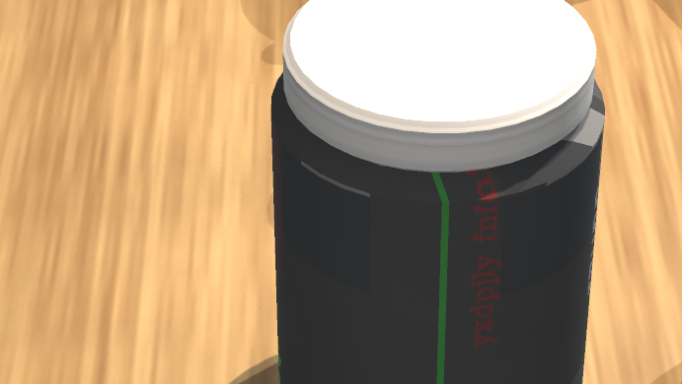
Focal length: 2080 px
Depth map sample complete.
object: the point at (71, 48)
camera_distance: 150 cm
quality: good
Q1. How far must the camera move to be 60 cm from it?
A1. 90 cm.

